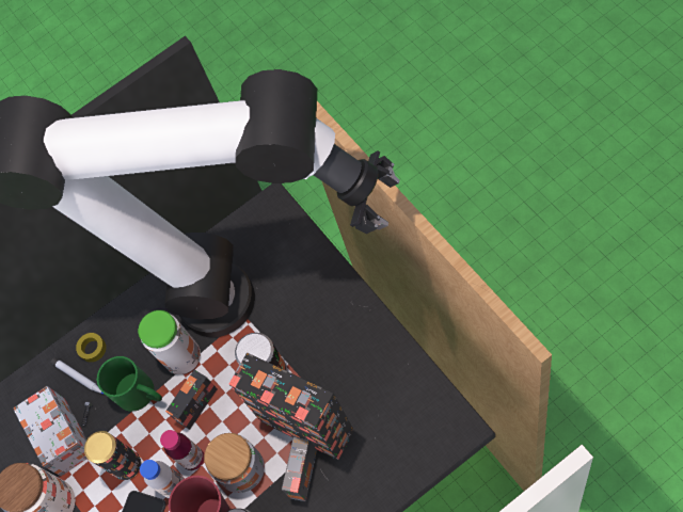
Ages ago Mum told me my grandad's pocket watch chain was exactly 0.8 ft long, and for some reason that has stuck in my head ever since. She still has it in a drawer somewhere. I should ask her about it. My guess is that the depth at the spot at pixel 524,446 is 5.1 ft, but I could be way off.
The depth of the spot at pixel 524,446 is 6.8 ft.
